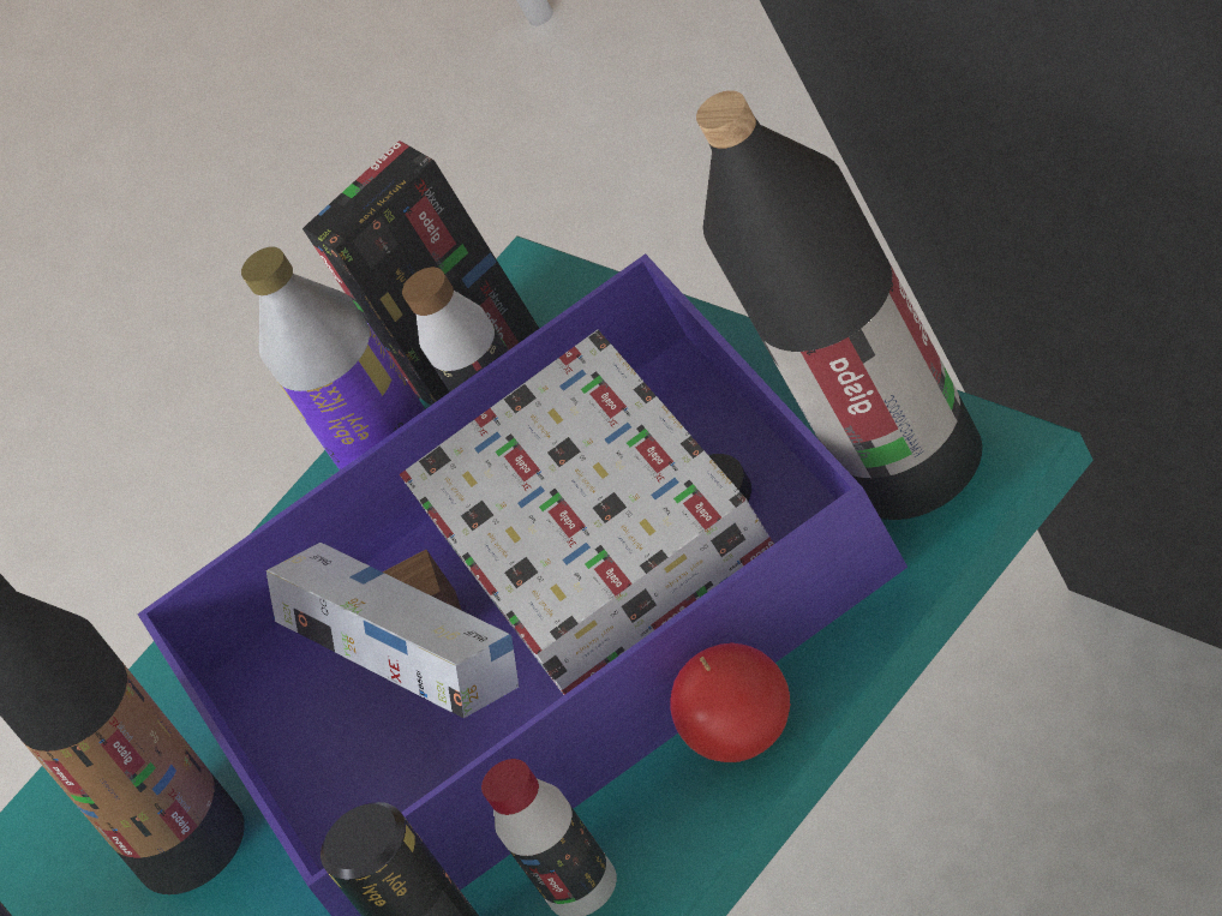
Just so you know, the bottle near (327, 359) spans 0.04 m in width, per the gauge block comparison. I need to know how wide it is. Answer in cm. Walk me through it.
Actual size ≈ 4.0 cm (given)
No estimate is needed, so the answer is 4.0 cm.
